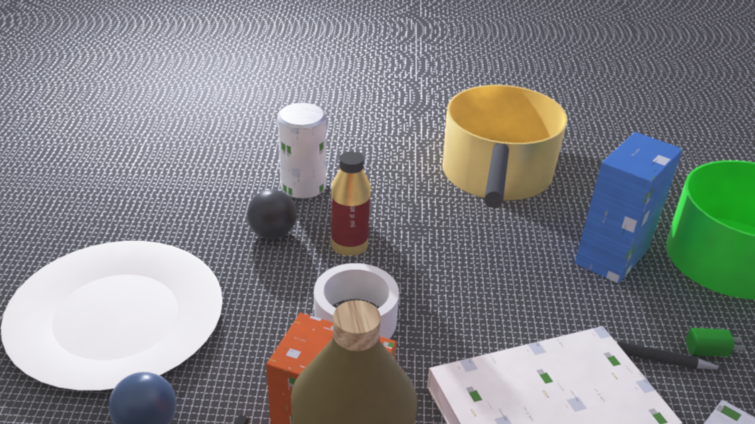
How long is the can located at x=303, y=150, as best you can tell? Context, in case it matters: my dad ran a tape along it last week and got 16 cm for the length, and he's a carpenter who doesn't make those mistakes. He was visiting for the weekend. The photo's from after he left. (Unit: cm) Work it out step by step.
Actual span ≈ 16.0 cm, as given
So the length is 16.0 cm.
